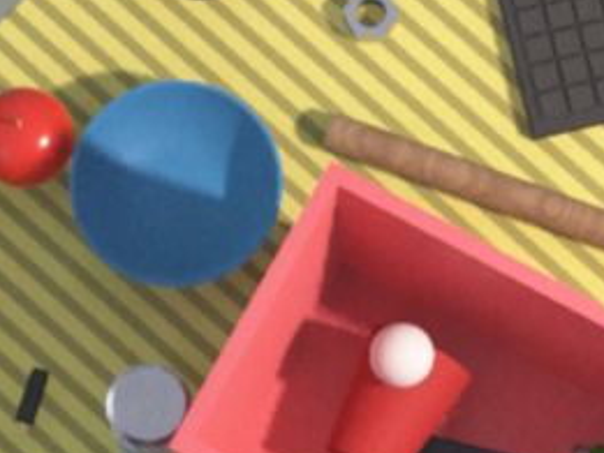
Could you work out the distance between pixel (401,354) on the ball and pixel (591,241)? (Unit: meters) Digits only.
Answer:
0.18
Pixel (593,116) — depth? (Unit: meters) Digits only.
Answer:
3.19
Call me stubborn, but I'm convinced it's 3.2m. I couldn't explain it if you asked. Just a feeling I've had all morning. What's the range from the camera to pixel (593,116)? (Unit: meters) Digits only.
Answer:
3.19
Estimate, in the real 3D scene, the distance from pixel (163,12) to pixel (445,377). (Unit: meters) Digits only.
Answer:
0.32
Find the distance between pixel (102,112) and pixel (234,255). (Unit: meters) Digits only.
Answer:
0.12
